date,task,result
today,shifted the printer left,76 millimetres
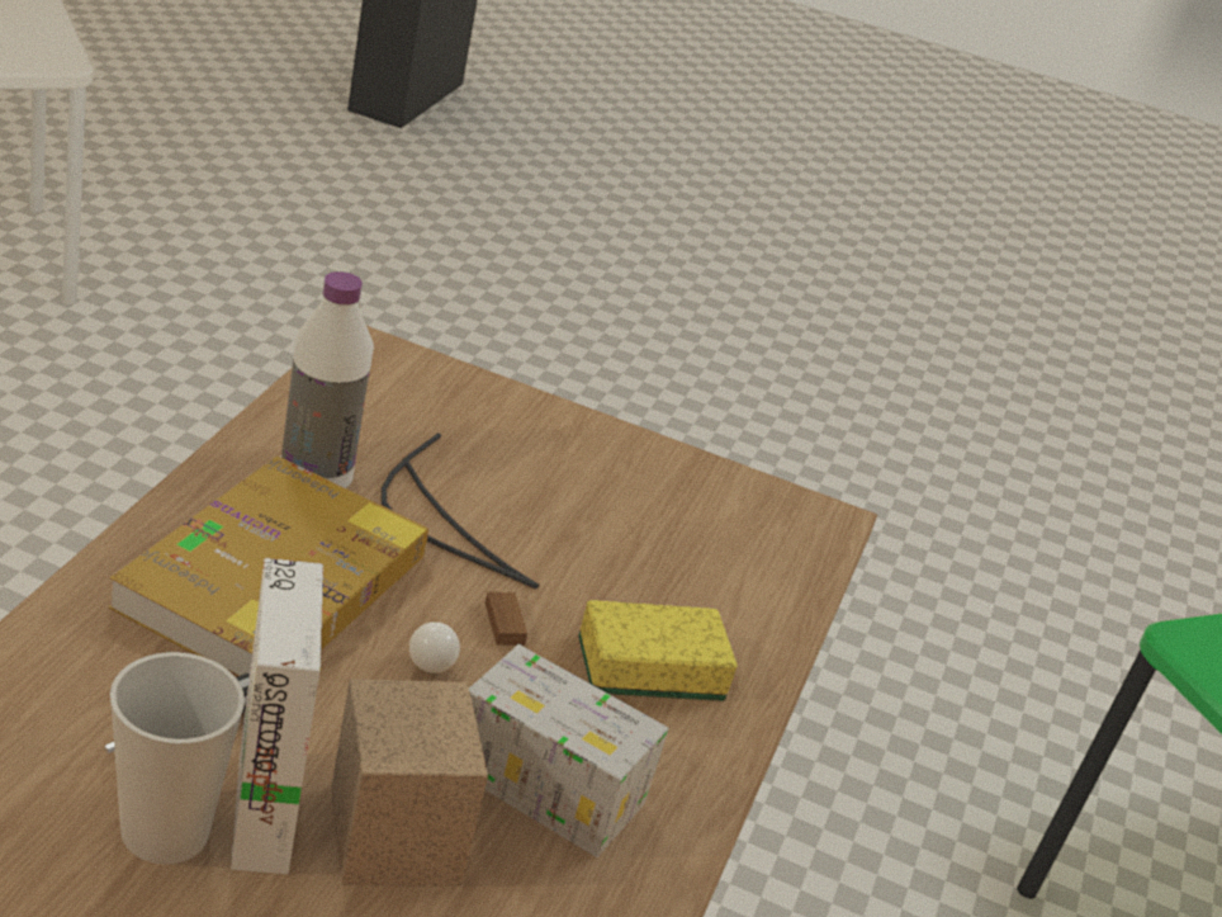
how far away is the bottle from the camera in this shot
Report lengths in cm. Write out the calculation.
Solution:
True size ≈ 6.0 cm
Edge pixels: (292, 371), (367, 383)
Size in the image = √((367 − 292)² + (383 − 371)²) = 76 px
Focal length ≈ 1710 px
Distance from the camera = focal length × true size / size in the image = 1710 × 6.0 / 76 = 135.0 cm
